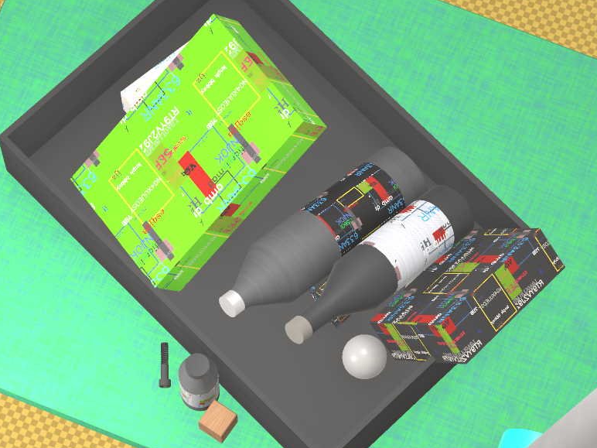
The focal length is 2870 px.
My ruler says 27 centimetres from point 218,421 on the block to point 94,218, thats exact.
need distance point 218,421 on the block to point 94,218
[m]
0.27
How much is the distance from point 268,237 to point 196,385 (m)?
0.17
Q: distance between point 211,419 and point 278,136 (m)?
0.31
